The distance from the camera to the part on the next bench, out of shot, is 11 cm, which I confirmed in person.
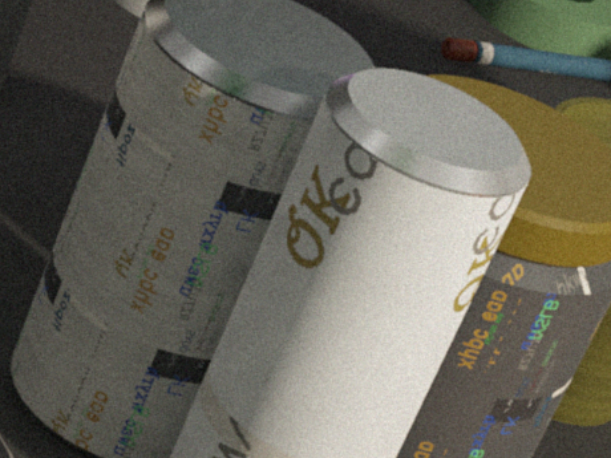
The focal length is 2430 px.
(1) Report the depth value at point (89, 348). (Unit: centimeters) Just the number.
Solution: 63.9
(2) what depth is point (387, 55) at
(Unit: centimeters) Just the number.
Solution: 96.4
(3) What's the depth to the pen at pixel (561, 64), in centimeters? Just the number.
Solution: 100.6
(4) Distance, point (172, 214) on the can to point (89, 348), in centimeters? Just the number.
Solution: 4.8
